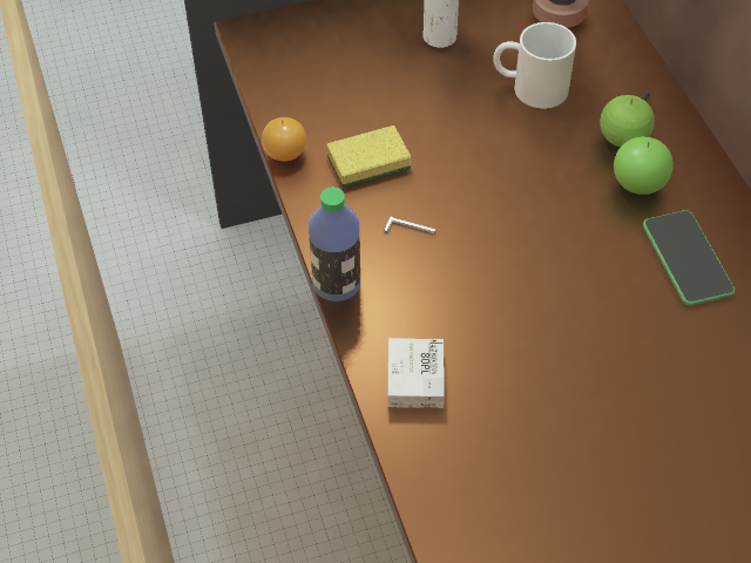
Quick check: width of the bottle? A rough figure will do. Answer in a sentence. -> Edge to edge, the bottle spans 6 centimeters.
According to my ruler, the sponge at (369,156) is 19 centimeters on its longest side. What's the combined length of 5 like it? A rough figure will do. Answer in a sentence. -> It works out to 95 centimeters.
